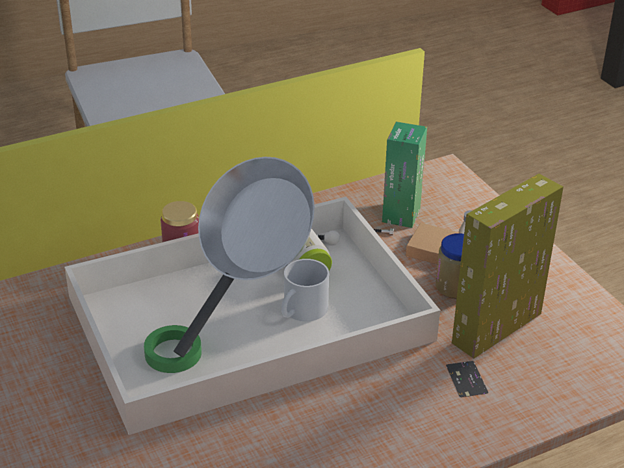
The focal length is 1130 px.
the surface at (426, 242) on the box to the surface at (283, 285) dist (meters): 0.31
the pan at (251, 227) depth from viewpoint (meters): 2.12
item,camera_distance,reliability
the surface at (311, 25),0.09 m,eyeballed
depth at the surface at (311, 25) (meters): 4.82
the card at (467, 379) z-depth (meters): 2.03
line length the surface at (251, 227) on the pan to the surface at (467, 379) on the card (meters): 0.49
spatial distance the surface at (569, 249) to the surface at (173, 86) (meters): 1.37
